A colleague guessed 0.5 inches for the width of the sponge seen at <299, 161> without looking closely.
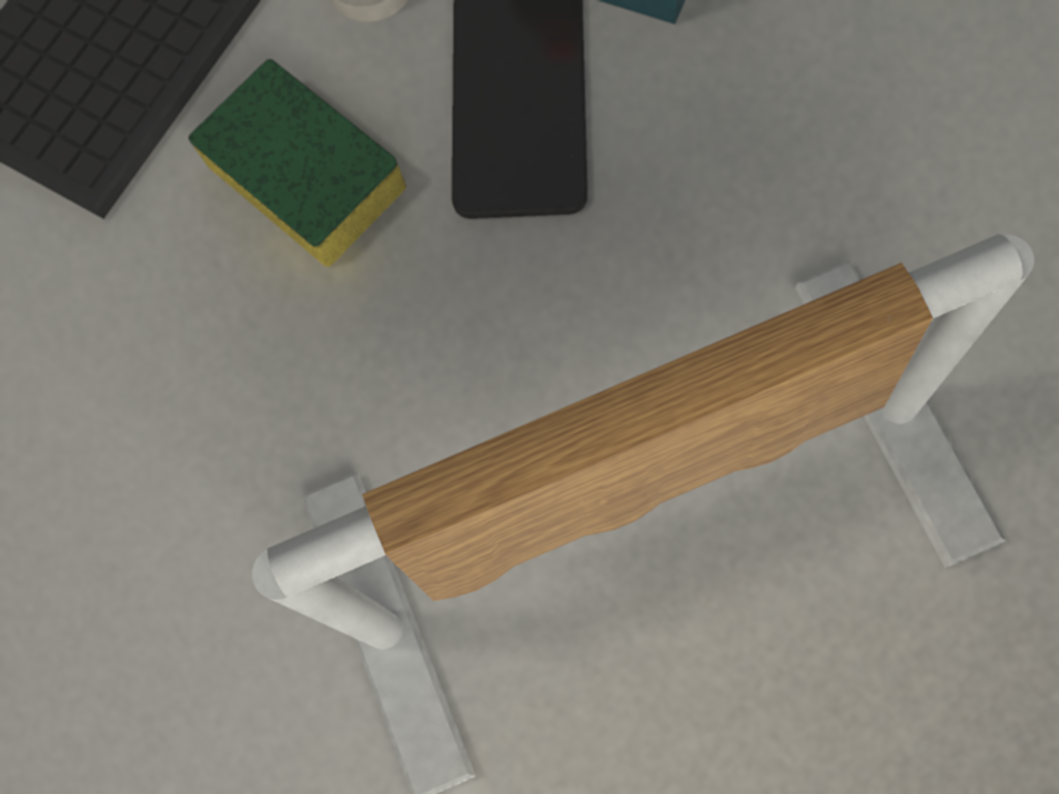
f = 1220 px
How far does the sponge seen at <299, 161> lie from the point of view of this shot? About 25.4 inches from the camera.
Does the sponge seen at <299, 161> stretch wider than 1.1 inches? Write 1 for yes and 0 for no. 1
